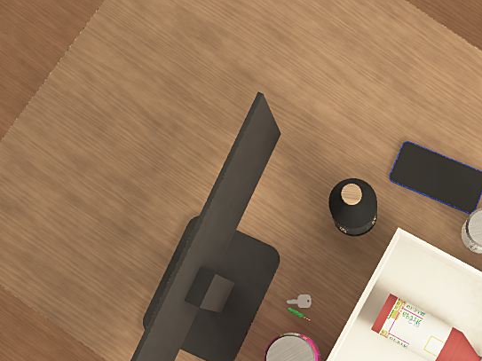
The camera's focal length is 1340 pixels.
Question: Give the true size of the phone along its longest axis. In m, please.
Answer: around 0.16 meters

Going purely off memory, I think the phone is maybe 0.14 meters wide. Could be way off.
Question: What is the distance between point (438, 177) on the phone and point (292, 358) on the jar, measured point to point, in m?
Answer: around 0.41 meters

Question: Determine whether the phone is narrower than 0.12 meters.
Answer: yes

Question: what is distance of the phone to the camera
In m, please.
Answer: around 2.28 meters

